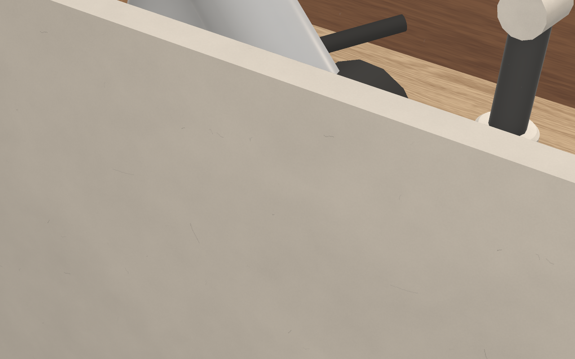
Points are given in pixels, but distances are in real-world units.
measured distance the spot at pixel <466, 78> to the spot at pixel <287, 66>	32.7 inches
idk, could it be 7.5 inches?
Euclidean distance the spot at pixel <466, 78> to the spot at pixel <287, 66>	32.7 inches
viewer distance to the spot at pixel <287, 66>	17.9 inches
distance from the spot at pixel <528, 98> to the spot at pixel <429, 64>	9.4 inches
